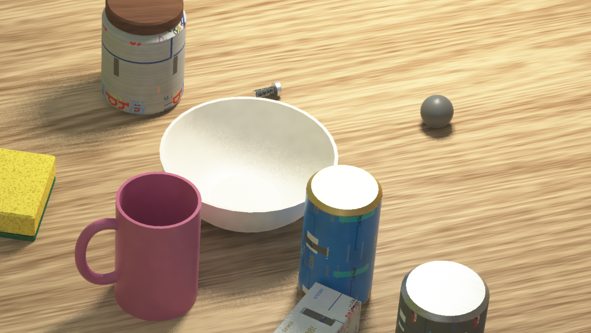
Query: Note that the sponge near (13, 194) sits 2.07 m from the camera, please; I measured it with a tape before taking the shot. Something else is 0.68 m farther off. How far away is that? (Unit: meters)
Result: 2.75
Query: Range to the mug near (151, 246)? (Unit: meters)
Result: 1.94
